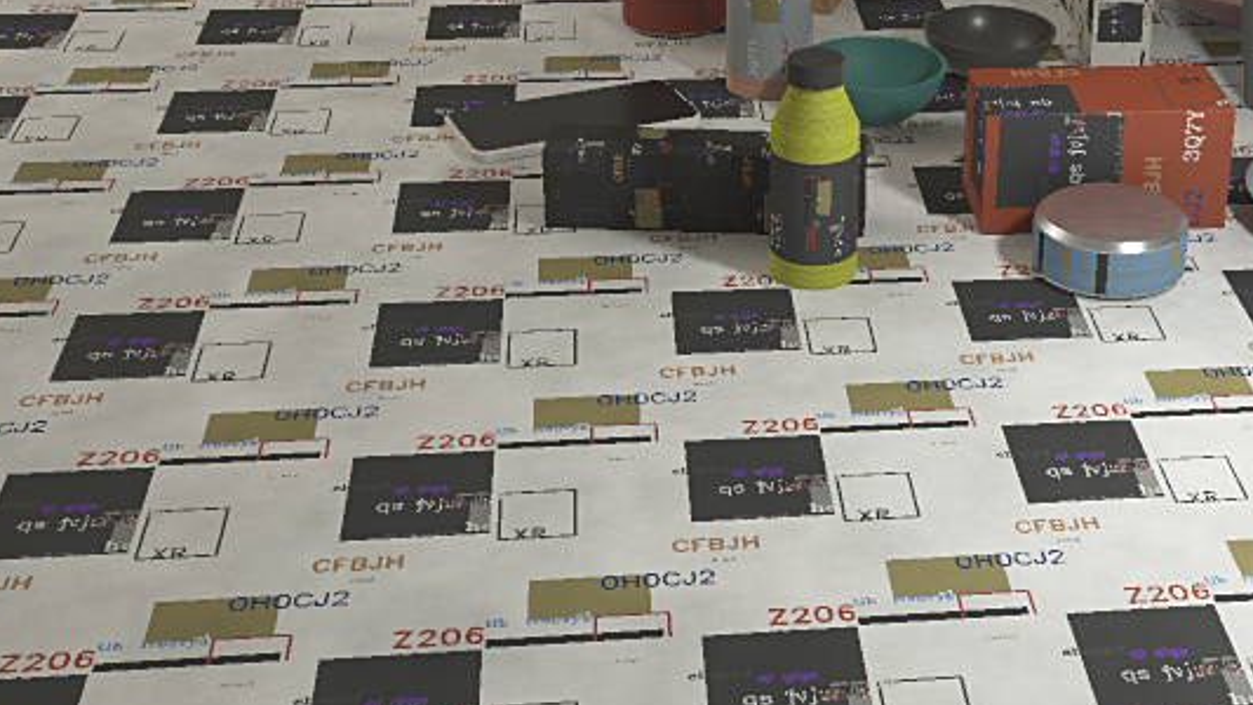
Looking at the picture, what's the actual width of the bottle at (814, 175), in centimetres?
4.5
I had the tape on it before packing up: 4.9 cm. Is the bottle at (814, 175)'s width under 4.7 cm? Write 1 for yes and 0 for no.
0
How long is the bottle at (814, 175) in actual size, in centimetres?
14.5
